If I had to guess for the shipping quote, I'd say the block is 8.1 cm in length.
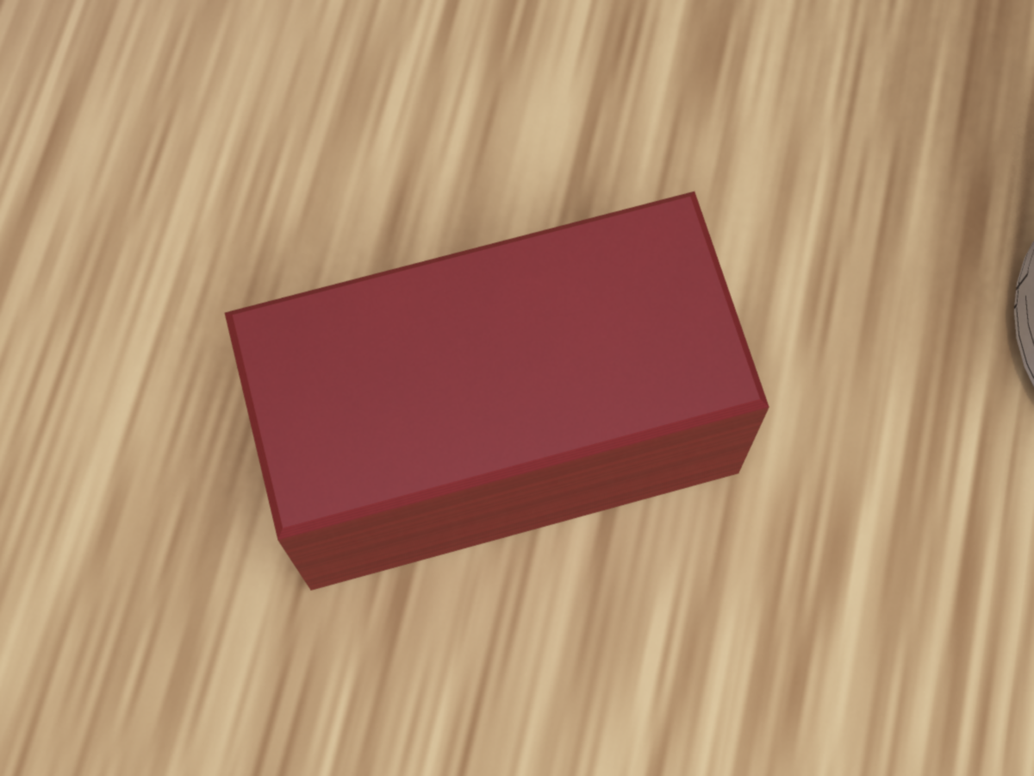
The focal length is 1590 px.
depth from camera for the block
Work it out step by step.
Actual span ≈ 7.8 cm
Endpoints: (258, 453), (742, 328)
Span in the image = √((742 − 258)² + (453 − 328)²) = 500 px
Distance from the camera = focal length × actual span / span in the image = 1590 × 7.8 / 500 = 24.8 cm
